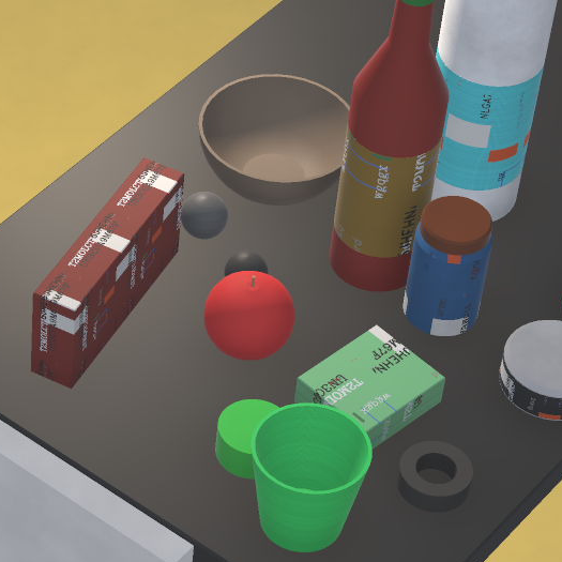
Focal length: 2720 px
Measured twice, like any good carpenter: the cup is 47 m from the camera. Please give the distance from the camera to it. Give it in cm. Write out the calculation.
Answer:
47 m can't be right, so I'll go by the picture.
Physical size ≈ 8.6 cm
Edge pixels: (252, 453), (354, 497)
Size in the image = √((354 - 252)² + (497 - 453)²) = 111 px
Distance = focal length · physical size / size in the image = 2720 · 8.6 / 111 = 210.7 cm
